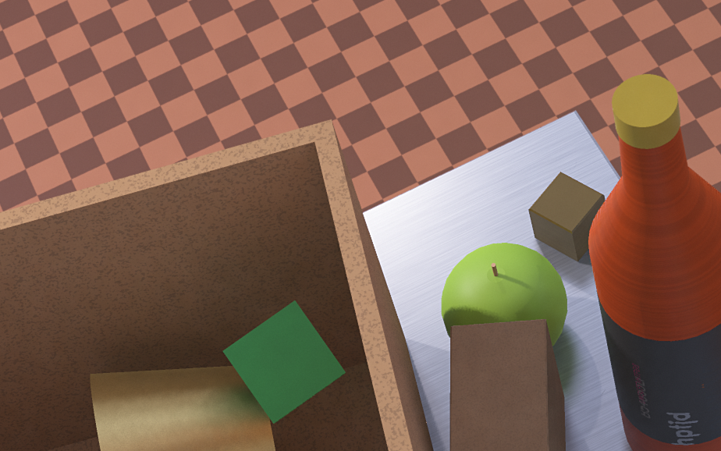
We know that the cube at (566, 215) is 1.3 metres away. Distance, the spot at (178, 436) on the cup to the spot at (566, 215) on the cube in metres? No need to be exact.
0.27 metres
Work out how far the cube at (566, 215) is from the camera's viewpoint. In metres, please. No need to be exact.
1.3 metres
